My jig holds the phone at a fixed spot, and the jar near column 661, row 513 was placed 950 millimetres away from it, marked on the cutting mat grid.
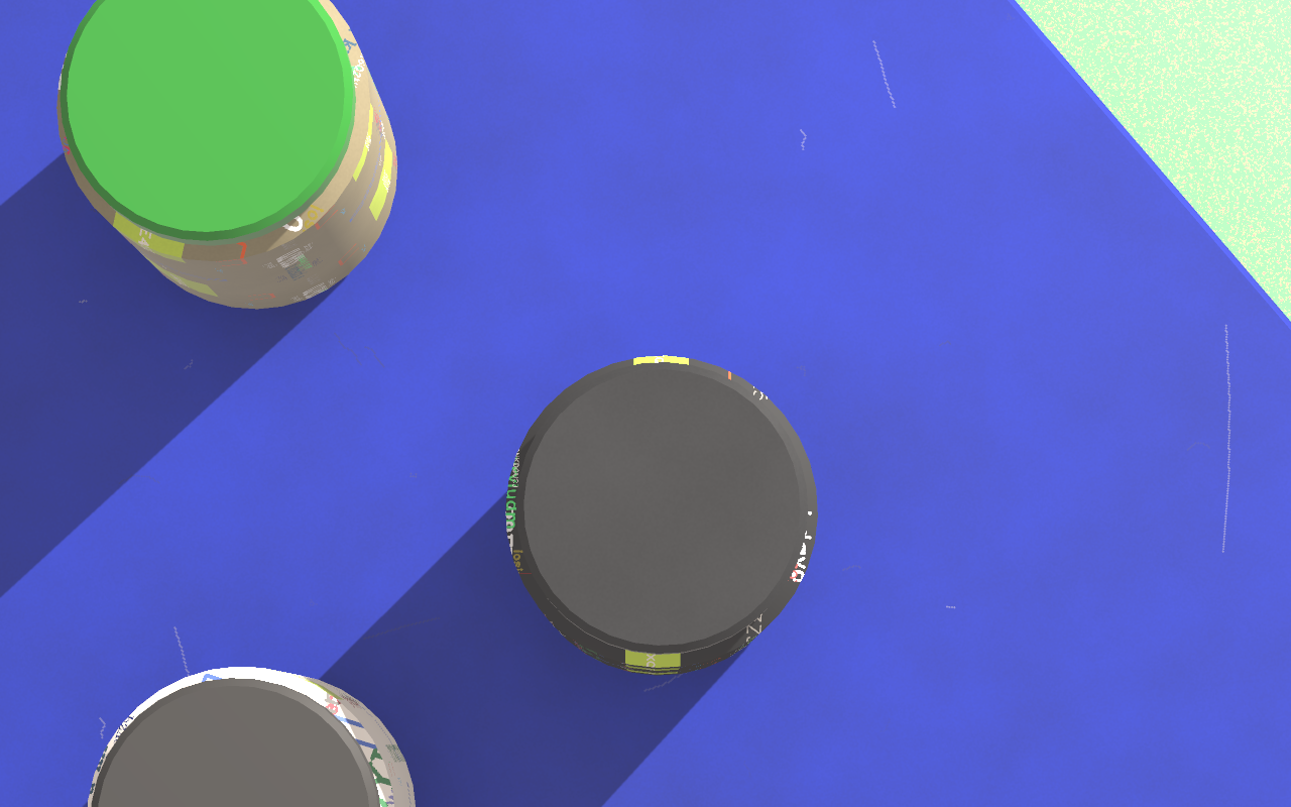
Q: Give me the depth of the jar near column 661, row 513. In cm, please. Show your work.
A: Depth = 95.0 cm (from the question)
Answer: 95.0 cm
